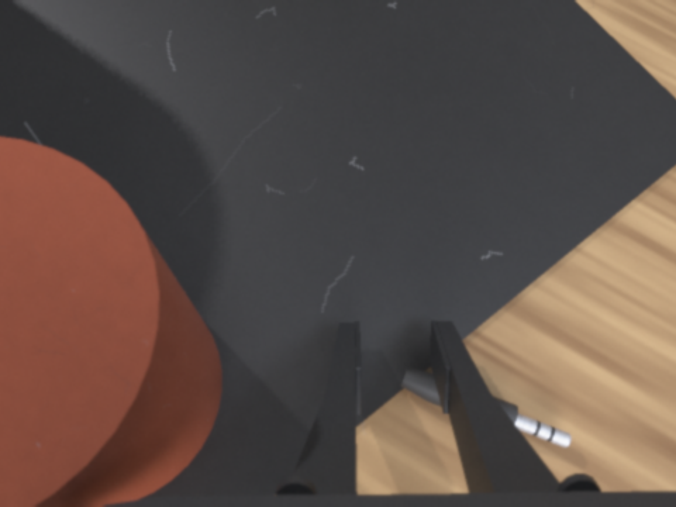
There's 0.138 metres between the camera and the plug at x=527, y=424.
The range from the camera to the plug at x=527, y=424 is 0.138 metres.
